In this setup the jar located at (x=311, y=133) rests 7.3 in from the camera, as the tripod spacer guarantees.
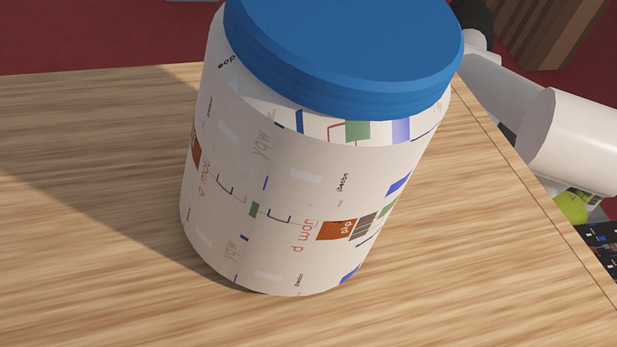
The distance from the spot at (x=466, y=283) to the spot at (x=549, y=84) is 89.5 in.
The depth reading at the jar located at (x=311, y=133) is 7.3 in.
